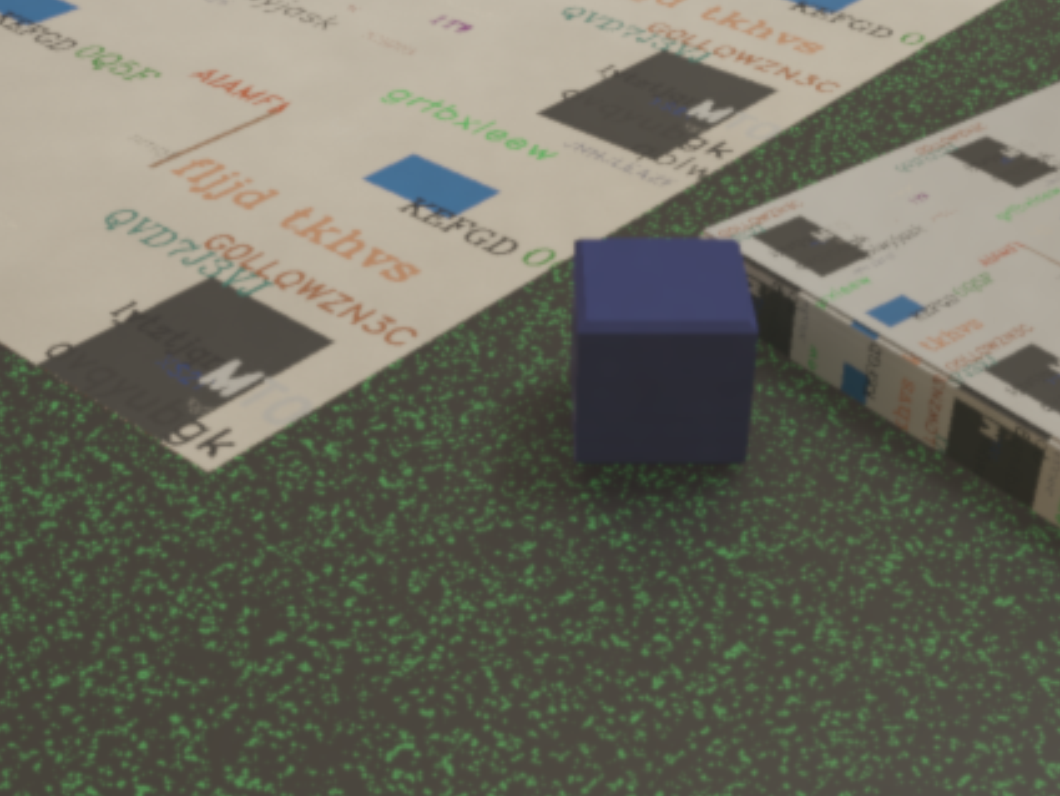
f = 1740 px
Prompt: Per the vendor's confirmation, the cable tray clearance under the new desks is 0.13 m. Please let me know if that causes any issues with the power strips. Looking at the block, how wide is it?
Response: Somewhere near 0.029 m.

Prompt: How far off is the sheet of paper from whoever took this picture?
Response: I'd say 0.401 m.

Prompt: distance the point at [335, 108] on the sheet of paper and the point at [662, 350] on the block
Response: About 0.151 m.

